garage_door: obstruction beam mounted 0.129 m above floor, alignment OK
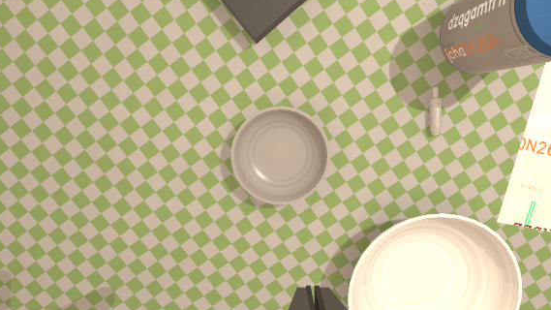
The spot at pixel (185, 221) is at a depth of 0.346 m.
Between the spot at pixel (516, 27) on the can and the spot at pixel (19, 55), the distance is 0.419 m.
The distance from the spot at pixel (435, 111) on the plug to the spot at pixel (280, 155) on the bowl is 0.155 m.
